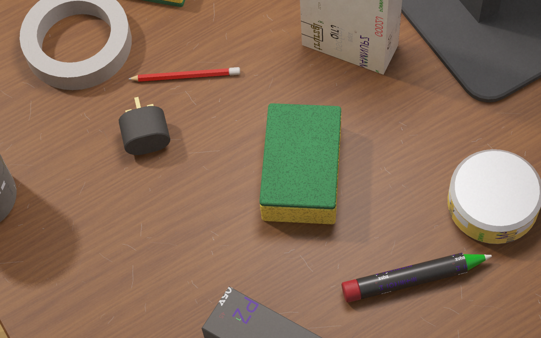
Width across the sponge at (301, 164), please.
7 centimetres or so.
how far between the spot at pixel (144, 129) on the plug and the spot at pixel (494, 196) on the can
Somewhere around 33.5 centimetres.
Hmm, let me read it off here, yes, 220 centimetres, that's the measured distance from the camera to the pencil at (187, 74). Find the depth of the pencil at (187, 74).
The answer is 220 centimetres.
